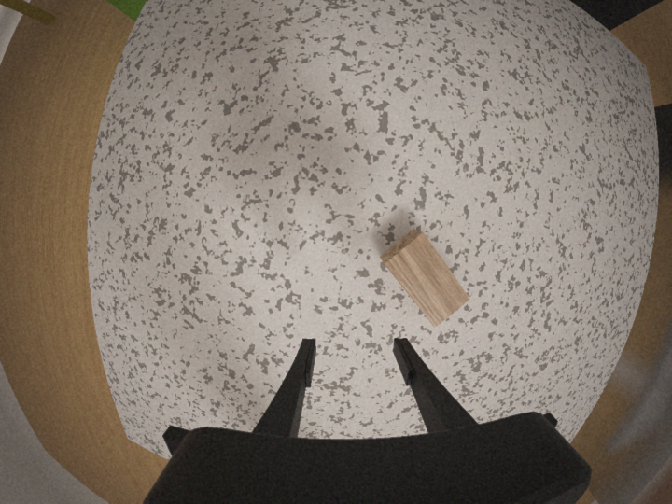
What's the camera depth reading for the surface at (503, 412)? 223 mm
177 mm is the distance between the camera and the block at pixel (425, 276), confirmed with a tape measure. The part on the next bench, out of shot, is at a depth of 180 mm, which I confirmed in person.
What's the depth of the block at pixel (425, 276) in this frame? 177 mm
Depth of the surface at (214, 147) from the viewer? 195 mm
